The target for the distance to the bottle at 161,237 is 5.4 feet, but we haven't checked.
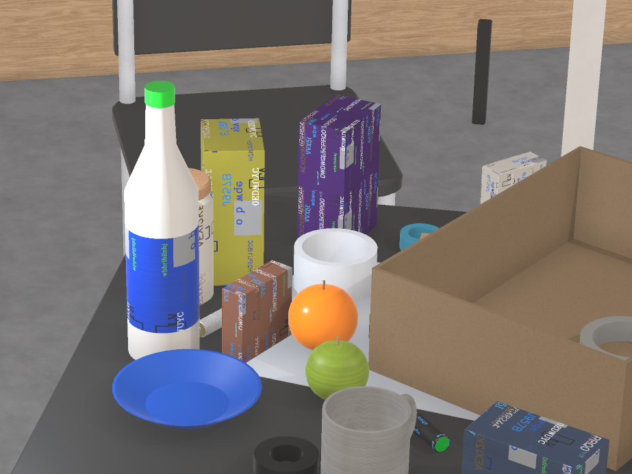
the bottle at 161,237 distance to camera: 6.9 feet
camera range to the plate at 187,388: 6.9 feet
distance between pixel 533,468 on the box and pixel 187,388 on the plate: 1.3 feet
